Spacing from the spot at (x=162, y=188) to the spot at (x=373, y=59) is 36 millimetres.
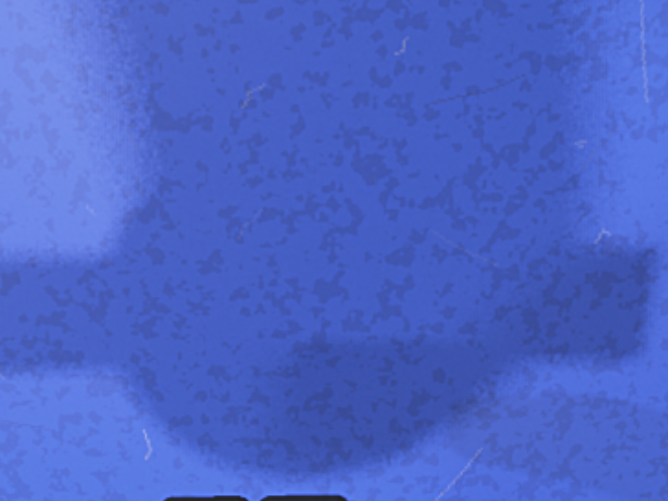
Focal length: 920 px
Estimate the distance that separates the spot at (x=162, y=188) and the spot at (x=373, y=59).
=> 36 millimetres
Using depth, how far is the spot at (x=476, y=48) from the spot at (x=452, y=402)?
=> 58 millimetres
